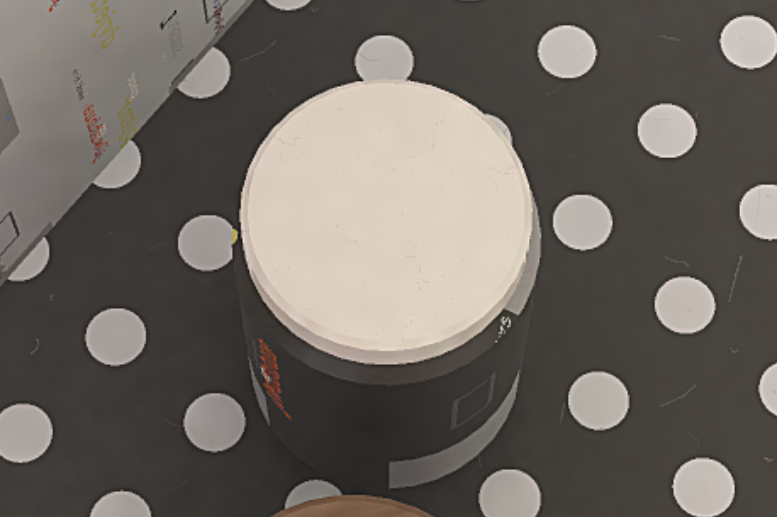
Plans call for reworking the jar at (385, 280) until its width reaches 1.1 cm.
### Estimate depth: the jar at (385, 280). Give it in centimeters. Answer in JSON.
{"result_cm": 62.6}

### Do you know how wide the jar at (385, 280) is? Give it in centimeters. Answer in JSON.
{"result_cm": 7.7}

